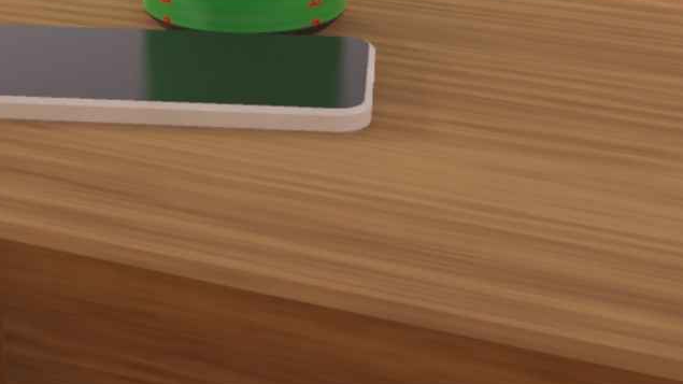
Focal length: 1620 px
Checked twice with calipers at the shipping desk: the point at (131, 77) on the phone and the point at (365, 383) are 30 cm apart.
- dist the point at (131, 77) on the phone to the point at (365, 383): 30 cm
